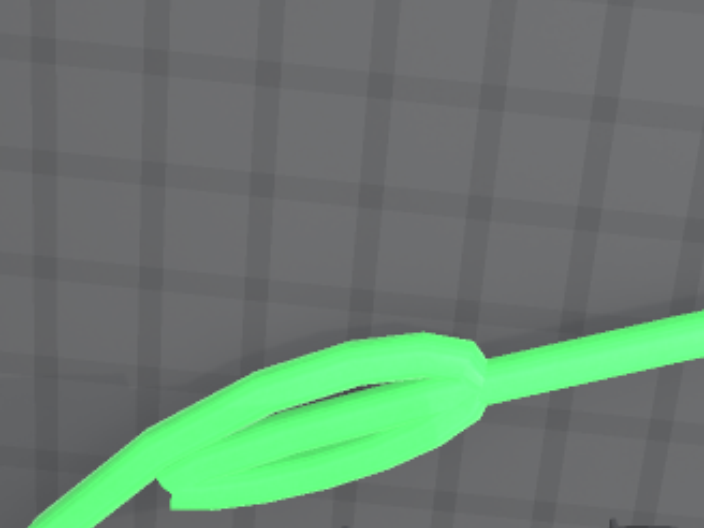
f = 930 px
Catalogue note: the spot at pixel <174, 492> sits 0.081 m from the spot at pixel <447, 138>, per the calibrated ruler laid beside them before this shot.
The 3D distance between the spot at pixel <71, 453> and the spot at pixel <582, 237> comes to 0.104 m.
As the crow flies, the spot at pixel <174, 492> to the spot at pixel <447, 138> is 0.081 m.
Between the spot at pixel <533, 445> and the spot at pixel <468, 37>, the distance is 0.075 m.
